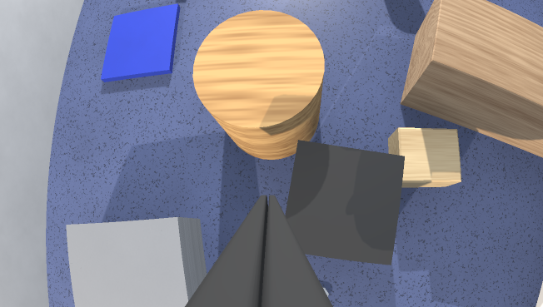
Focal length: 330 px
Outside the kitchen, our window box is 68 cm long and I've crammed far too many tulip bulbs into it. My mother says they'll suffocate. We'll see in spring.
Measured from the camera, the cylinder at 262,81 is 13 cm away.
